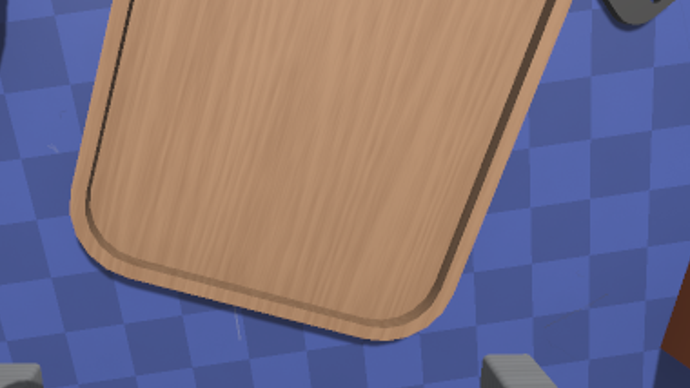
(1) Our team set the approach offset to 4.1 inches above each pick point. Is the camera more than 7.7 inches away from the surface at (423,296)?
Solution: yes
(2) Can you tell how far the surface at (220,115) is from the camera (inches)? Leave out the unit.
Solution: 8.4
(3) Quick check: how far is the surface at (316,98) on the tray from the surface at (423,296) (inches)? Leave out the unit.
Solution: 3.4
